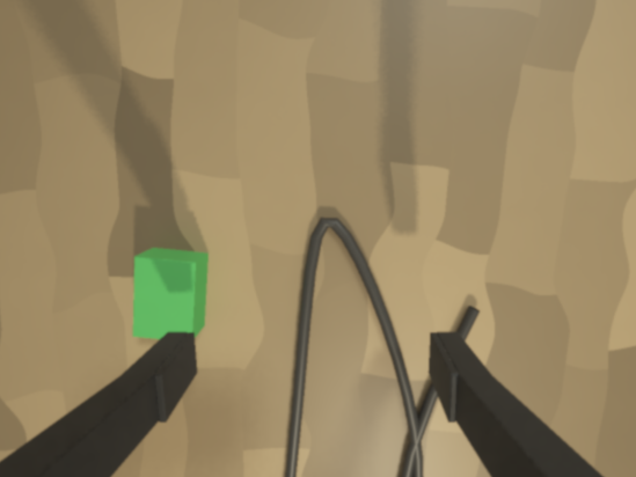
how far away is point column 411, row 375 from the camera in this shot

195 mm

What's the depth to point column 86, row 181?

183 mm

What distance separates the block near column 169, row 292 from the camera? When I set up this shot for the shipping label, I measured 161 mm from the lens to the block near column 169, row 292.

161 mm

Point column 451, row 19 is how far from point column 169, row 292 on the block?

155 mm

